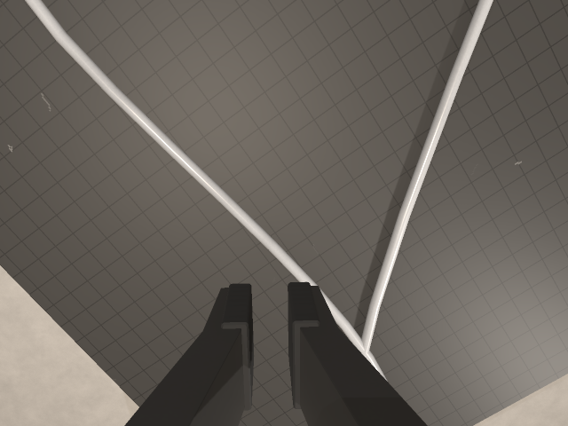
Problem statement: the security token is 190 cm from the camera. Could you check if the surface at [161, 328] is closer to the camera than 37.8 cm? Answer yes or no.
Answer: yes
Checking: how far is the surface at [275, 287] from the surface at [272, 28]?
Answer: I get 13.9 cm.
